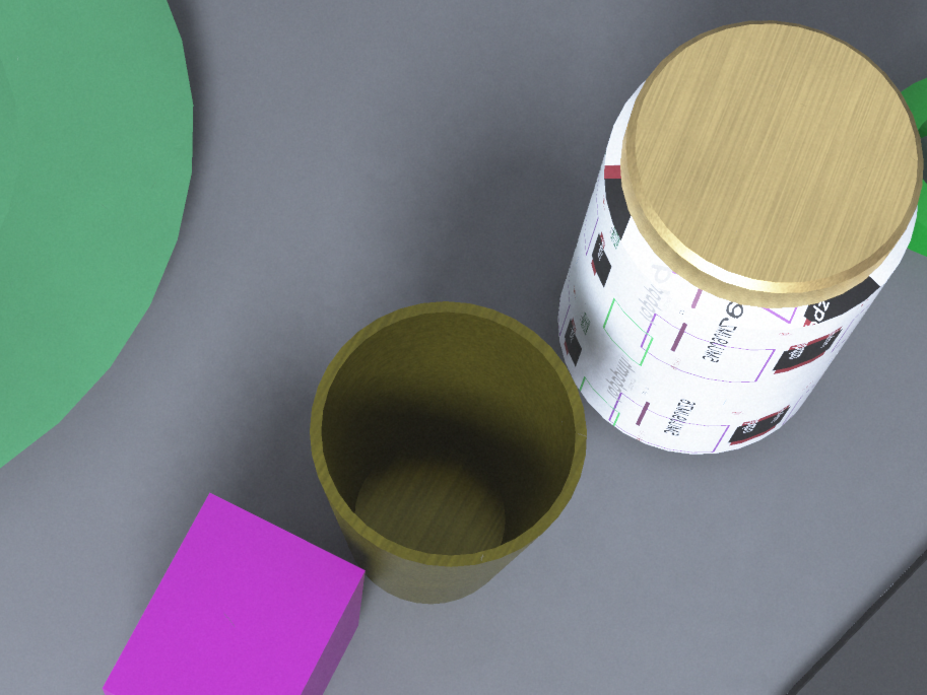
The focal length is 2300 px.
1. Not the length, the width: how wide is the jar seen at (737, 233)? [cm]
~7.8 cm
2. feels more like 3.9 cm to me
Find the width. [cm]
~7.8 cm
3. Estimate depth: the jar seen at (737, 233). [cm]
~57 cm
